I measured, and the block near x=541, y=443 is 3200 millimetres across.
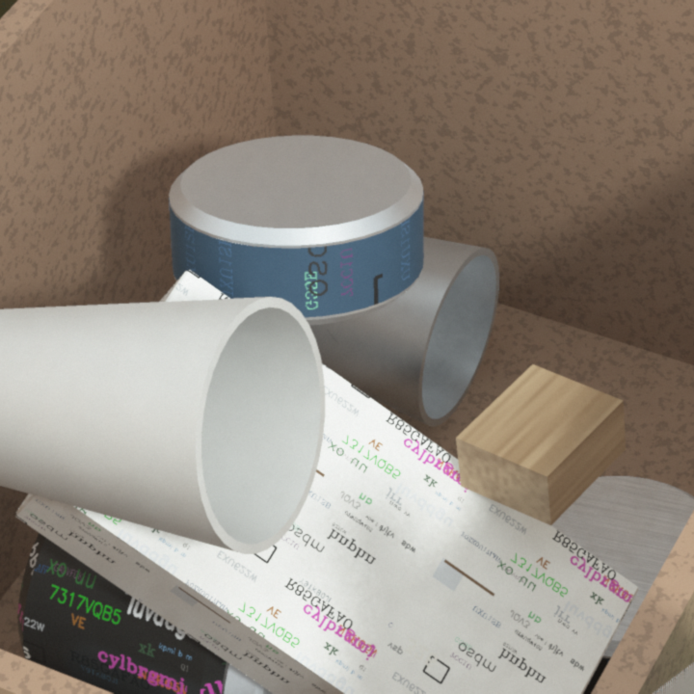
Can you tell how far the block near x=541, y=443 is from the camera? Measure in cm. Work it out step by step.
3200 millimetres can't be right, so I'll go by the picture.
True span ≈ 5.0 cm
Edge pixels: (488, 497), (594, 389)
Span in pixels = √((594 − 488)² + (497 − 389)²) = 151 px
Focal length ≈ 2730 px
Depth = focal length × true span ÷ span in pixels = 2730 × 5.0 ÷ 151 = 90.4 cm
